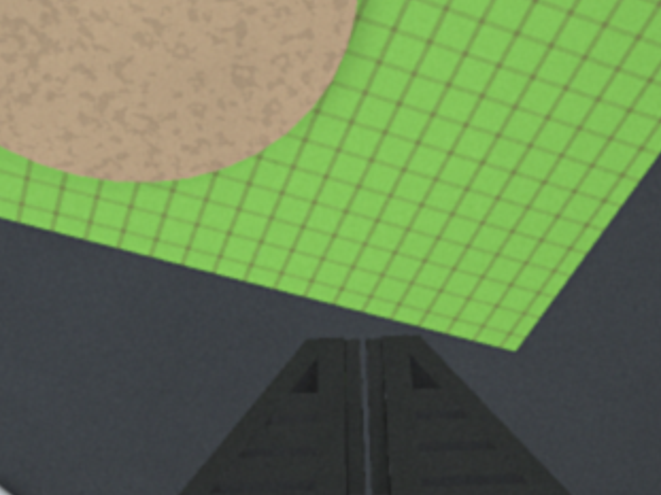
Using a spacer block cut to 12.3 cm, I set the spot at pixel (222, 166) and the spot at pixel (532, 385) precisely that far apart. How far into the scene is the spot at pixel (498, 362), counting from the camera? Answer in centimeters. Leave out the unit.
28.8
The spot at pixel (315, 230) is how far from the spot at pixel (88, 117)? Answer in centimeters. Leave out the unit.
6.4
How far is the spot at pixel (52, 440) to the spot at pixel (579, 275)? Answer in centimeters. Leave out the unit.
17.2
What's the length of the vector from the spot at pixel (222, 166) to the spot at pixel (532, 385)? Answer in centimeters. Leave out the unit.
12.3
